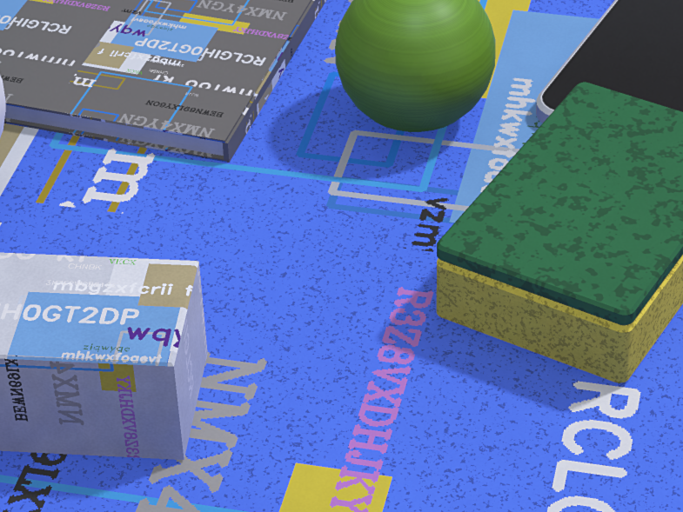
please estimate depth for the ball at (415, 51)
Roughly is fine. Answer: ~69 cm
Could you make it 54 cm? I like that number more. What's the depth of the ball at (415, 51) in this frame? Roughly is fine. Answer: ~69 cm
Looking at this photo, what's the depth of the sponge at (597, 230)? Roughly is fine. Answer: ~64 cm
